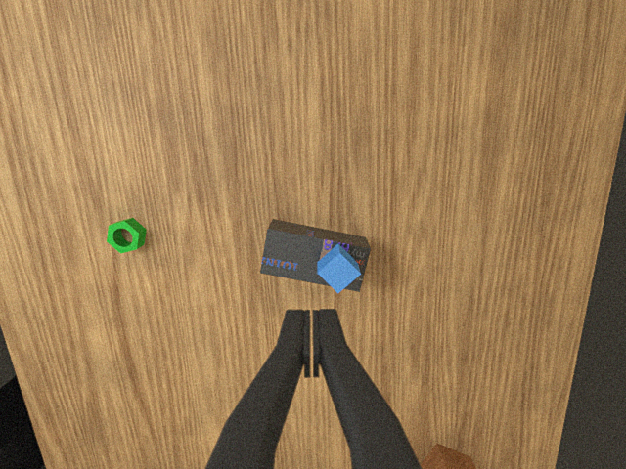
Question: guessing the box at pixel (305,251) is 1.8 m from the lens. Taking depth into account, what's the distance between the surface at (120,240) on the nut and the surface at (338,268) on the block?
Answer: about 0.24 m

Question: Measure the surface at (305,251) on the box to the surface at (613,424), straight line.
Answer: about 1.946 m

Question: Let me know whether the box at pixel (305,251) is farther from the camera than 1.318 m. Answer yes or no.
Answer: no

